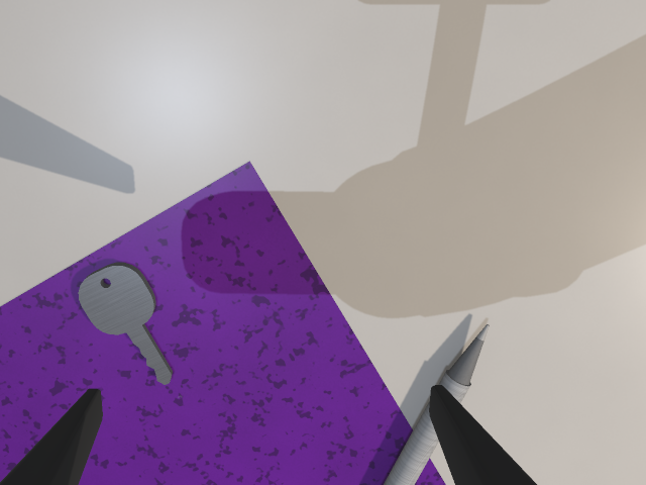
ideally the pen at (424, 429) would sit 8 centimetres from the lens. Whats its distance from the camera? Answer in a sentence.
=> Relative to the camera, the pen at (424, 429) sits at a depth of 27 centimetres.
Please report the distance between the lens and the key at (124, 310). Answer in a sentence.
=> The depth of the key at (124, 310) is 25 centimetres.
